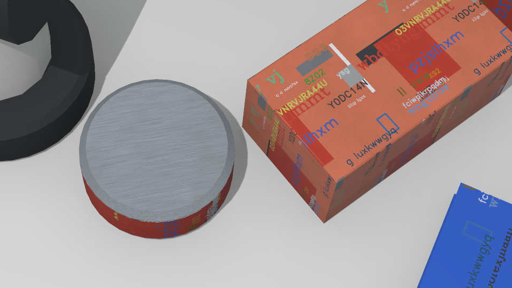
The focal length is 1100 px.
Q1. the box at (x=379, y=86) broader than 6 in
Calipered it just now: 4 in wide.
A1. No.

